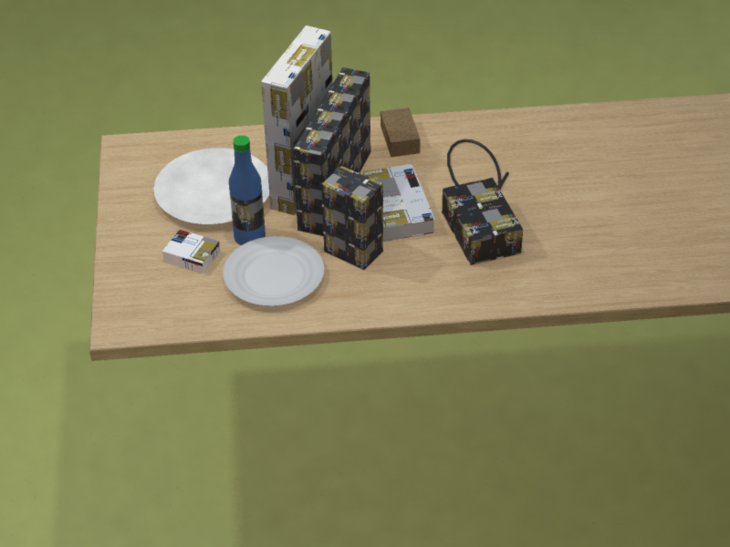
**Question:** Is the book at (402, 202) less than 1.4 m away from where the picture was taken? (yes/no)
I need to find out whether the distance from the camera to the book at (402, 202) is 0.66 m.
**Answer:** No

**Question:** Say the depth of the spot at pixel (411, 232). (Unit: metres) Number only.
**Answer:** 2.87

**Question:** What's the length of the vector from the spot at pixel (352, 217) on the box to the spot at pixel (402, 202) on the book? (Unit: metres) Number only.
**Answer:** 0.19

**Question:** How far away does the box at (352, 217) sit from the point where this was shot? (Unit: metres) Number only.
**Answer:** 2.73

